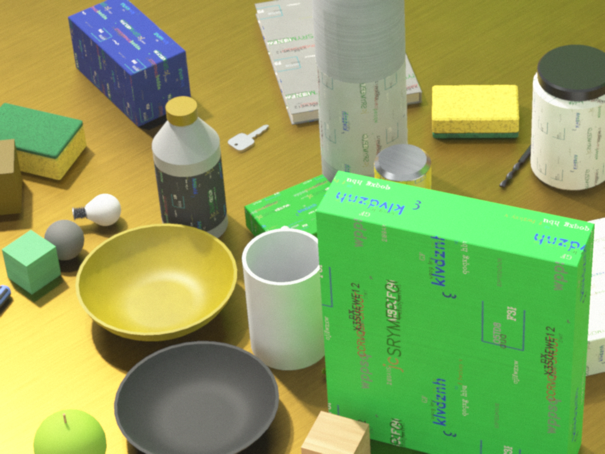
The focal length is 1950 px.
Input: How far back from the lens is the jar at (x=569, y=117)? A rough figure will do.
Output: ~1.9 m.
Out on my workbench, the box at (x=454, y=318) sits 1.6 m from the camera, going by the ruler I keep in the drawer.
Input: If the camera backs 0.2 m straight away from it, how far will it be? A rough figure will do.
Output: 1.8 m.
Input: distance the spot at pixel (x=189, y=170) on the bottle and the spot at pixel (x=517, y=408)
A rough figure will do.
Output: ~0.4 m.
